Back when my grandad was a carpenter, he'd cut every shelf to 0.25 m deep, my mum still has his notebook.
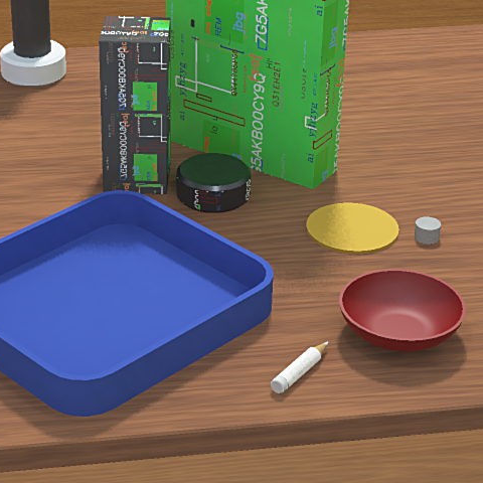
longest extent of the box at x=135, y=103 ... 0.2 m
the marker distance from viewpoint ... 1.3 m
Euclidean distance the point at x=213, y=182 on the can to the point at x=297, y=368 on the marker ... 0.3 m
